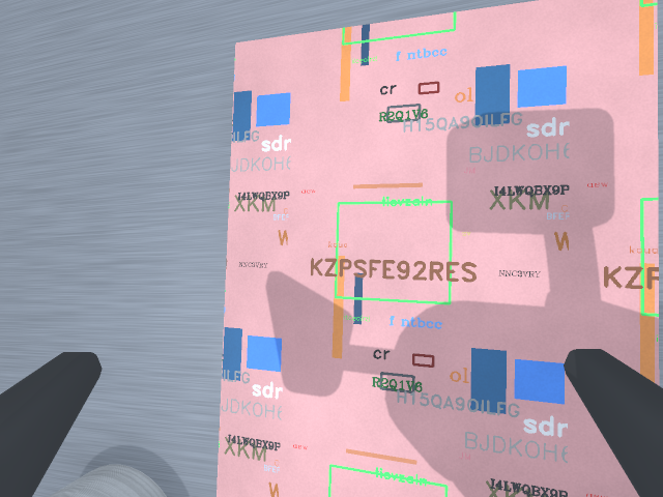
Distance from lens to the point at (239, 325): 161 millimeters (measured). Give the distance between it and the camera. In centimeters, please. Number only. 16.1
